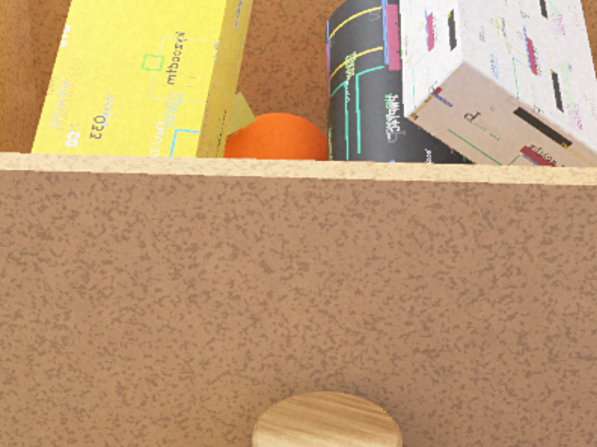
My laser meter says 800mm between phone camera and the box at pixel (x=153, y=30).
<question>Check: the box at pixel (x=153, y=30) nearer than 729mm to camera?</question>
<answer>No.</answer>
